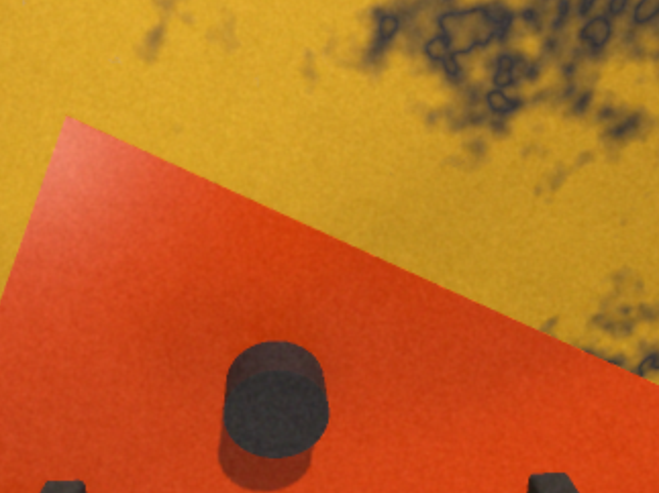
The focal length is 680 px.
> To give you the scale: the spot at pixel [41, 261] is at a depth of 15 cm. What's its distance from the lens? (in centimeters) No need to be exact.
15 cm, as you mentioned.
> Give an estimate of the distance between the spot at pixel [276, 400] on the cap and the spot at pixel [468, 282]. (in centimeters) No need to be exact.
I get 5 cm.
